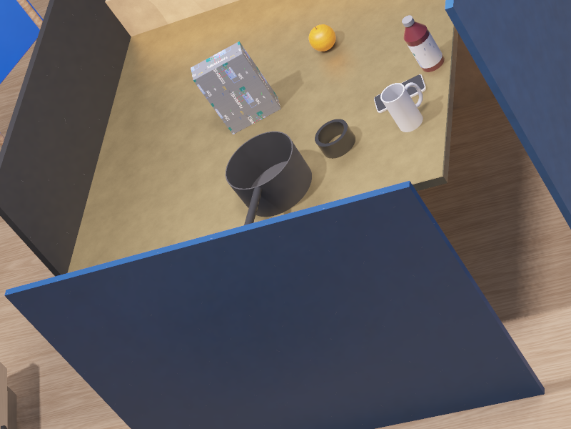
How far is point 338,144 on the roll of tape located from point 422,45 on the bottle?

Looks like 1ft.

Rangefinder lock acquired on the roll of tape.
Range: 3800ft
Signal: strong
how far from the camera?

Roughly 14ft. The 3800ft figure must have the wrong number or unit.

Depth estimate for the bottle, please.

Close to 14ft.

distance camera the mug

14ft from the camera.

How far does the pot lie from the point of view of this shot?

The depth is 14ft.

